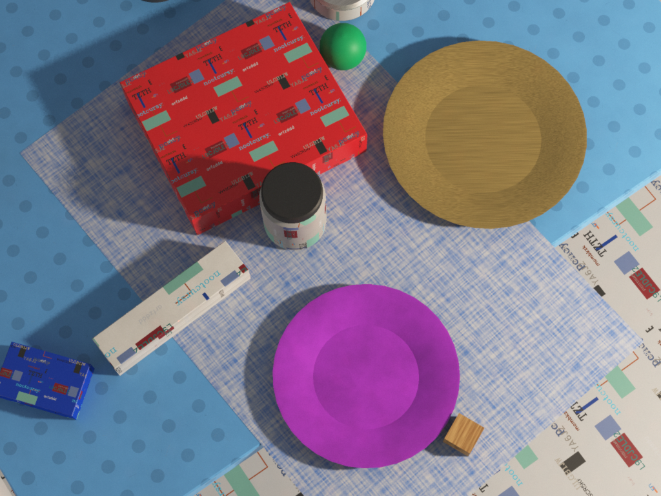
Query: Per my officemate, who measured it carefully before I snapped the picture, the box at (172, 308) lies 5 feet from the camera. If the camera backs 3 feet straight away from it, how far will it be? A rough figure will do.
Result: That would be 8 feet.
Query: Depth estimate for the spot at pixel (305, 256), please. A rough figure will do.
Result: Depth: 5 feet.
